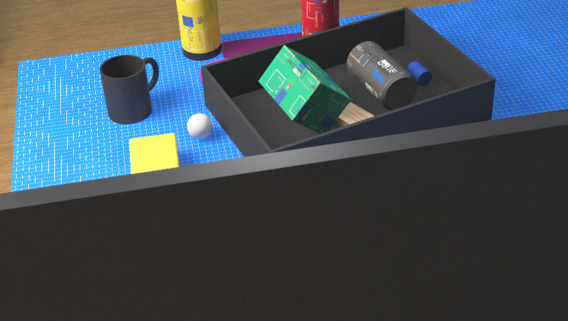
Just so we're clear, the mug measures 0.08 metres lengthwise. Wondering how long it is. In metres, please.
0.08 metres.
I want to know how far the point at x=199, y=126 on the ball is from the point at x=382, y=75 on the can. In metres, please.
0.21 metres.
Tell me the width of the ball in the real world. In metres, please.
0.03 metres.
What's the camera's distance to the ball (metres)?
1.08 metres.
